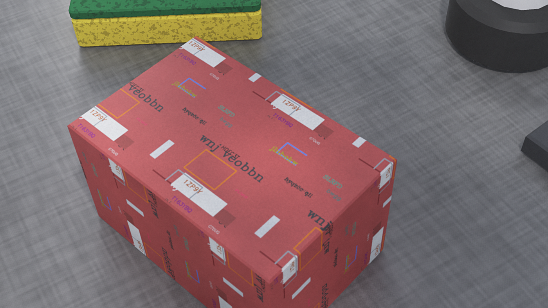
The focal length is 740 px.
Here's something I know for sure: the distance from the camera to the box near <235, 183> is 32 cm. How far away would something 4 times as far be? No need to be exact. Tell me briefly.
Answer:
That comes to 128 cm.
